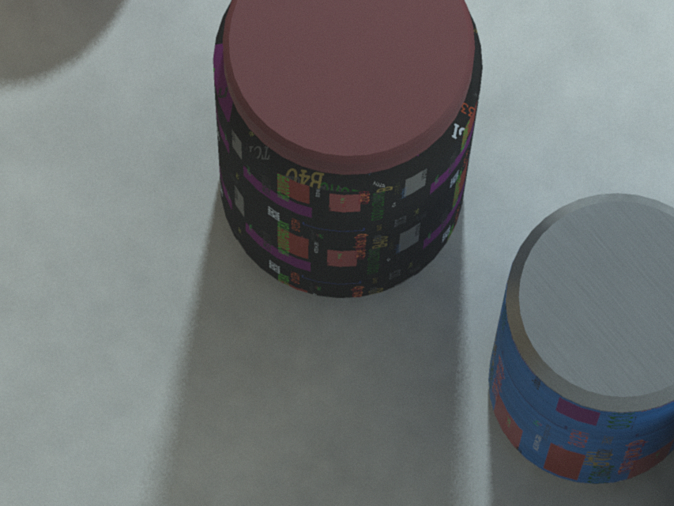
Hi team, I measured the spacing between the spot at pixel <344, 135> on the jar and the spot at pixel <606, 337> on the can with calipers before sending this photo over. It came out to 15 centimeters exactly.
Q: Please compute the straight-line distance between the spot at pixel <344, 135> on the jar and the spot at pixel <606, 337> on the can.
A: 15 centimeters
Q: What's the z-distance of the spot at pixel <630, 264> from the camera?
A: Roughly 157.1 centimeters
